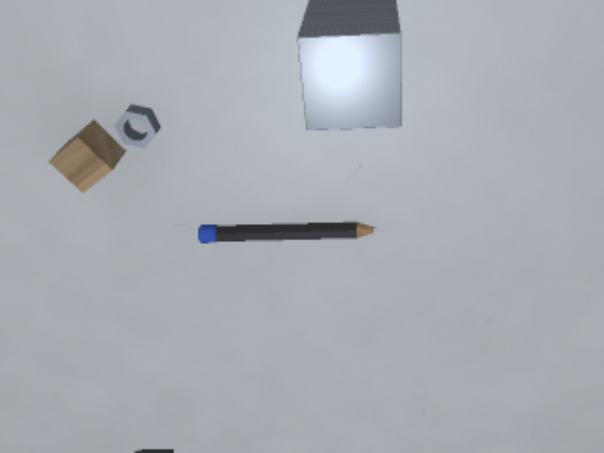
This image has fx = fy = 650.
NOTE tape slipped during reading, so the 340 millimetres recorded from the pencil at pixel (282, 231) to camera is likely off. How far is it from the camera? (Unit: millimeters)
roughly 381 millimetres

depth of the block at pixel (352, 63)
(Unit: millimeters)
roughly 269 millimetres

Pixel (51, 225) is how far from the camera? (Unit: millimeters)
roughly 405 millimetres

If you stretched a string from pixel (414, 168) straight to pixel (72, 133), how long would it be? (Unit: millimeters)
roughly 190 millimetres

